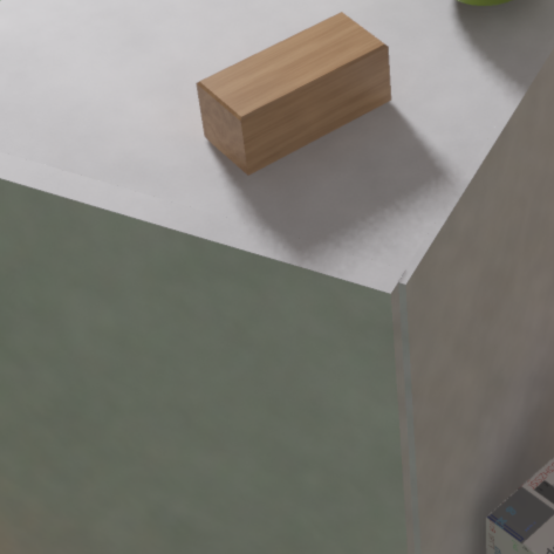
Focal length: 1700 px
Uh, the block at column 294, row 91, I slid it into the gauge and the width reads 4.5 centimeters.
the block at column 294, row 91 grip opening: 4.5 centimeters
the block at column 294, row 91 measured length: 8.9 centimeters
